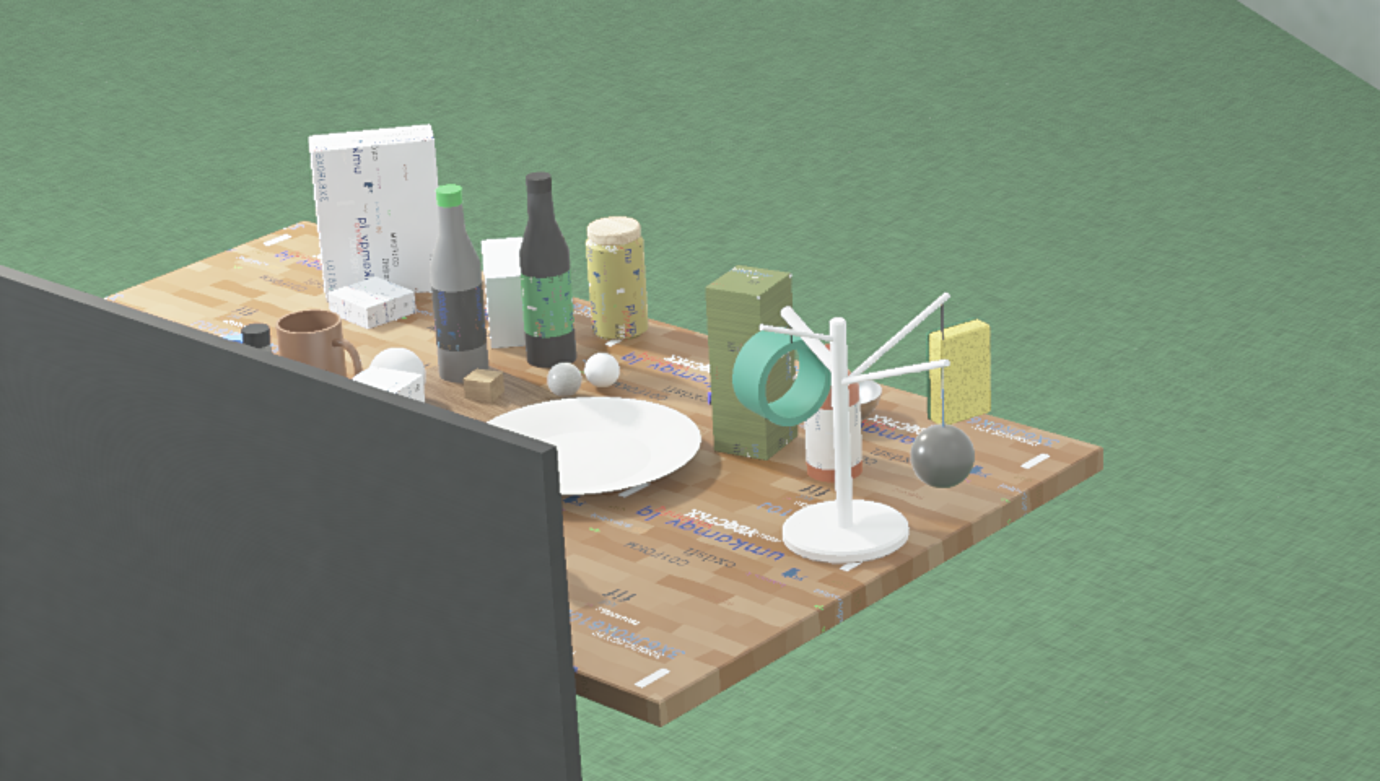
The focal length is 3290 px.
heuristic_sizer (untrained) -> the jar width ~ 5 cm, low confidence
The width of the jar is 7 cm.
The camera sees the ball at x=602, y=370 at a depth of 382 cm.
